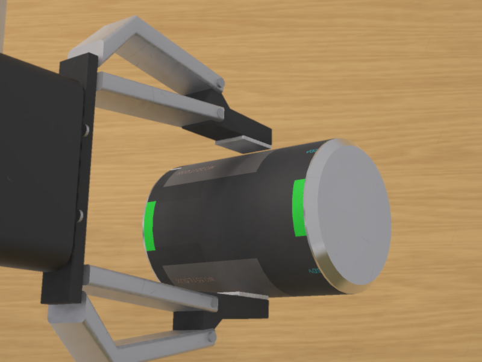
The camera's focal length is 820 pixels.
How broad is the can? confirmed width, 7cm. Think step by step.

Real span: about 7.0 cm (from the question)
No estimate is needed, so the answer is 7.0 cm.
